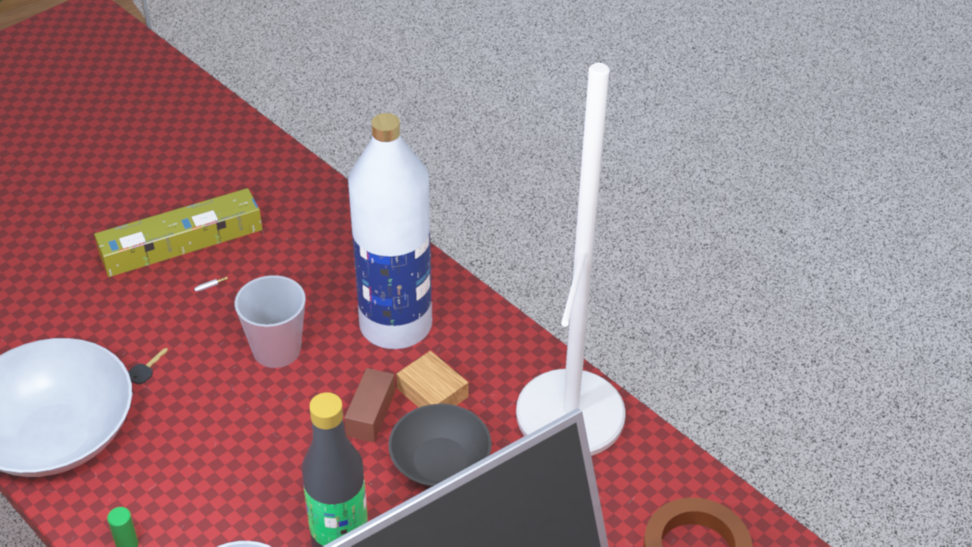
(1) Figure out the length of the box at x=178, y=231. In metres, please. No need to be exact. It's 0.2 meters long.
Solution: 0.2 meters, going by the figure you gave.
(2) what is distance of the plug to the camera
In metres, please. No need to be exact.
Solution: It's 1.7 meters away.
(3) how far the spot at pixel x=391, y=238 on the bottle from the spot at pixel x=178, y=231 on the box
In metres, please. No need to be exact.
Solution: It comes to 0.3 meters.
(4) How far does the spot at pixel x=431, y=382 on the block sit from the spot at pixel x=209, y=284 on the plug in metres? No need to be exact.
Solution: I get 0.3 meters.
